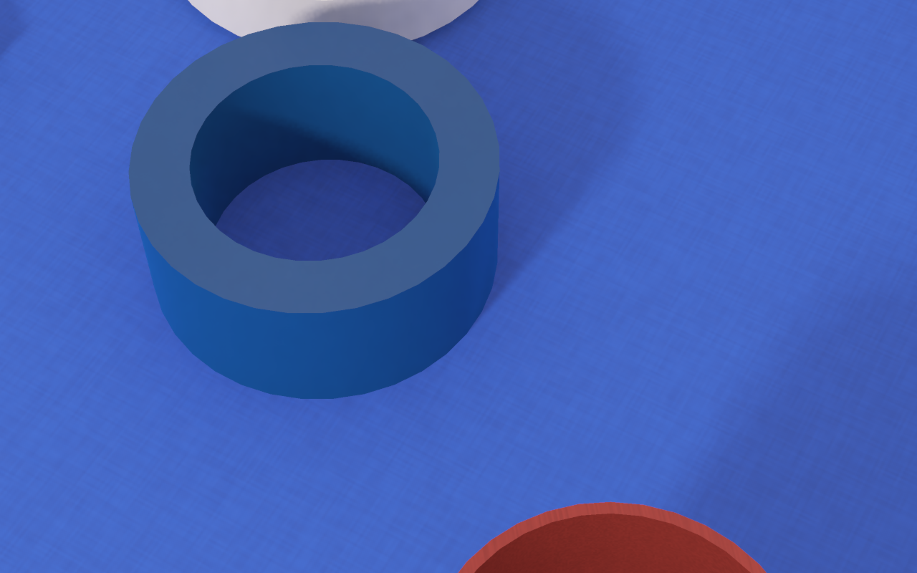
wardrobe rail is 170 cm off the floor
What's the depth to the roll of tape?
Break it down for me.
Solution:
Real size: about 10.9 cm
Edges: (134, 210), (498, 210)
Size in the image = 498 - 134 = 364 px
Focal length: about 1760 px
Distance = focal length * real size / size in the image = 1760 * 10.9 / 364 = 52.7 cm
